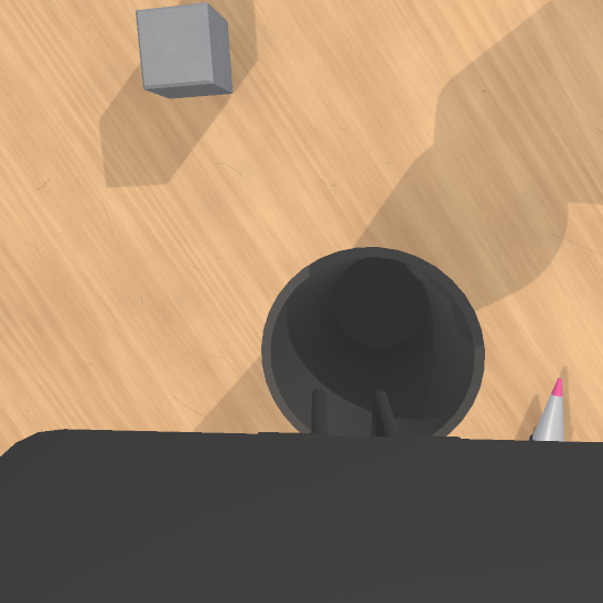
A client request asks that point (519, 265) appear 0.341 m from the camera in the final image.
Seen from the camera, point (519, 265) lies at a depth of 0.248 m.
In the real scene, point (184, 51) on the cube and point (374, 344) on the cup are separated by 0.146 m, point to point.
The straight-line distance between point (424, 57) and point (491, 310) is 0.111 m.
